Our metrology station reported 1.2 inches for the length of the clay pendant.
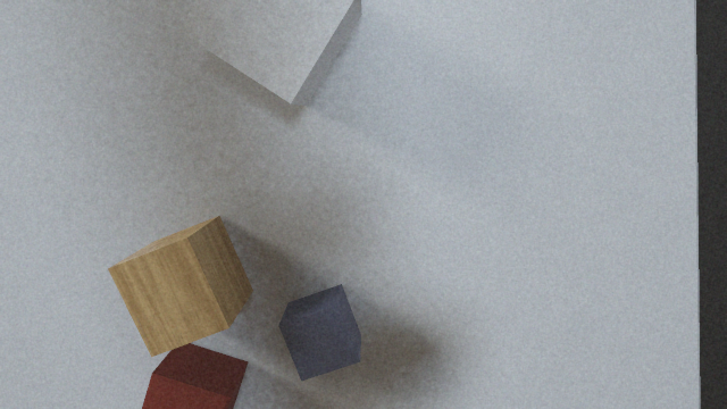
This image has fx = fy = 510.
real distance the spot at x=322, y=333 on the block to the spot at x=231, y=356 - 2.2 inches
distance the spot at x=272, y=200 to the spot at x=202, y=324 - 2.4 inches
